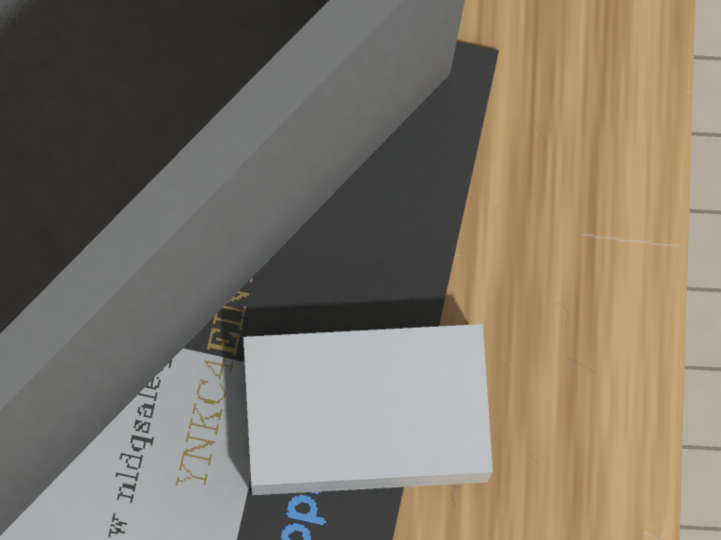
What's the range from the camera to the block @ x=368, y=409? 67.9 centimeters
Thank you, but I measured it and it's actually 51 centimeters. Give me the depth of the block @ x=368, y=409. 51 centimeters
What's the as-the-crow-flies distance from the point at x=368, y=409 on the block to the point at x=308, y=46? 8.8 centimeters
